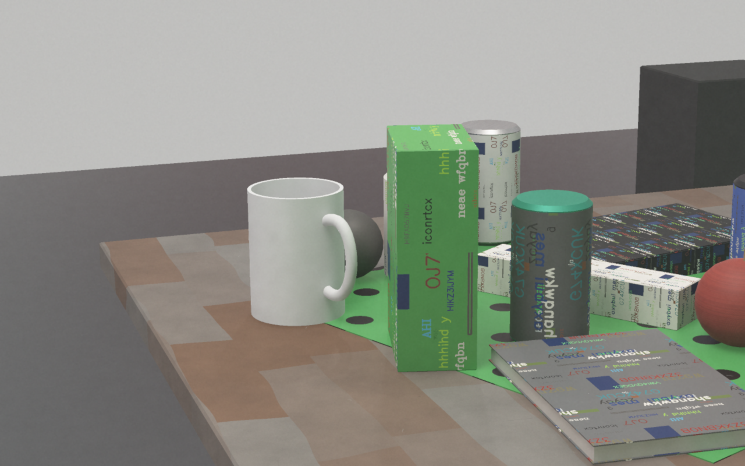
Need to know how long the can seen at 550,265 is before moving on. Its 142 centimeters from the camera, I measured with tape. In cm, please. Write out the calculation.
Distance from the camera ~ 142.0 cm (from the question)
Endpoints: (550, 338), (552, 190)
Apparent size = sqrt((552 - 550)**2 + (338 - 190)**2) = 148 px
Focal length ~ 1460 px
Real size = distance from the camera * apparent size / focal length = 142.0 * 148 / 1460 = 14.4 cm
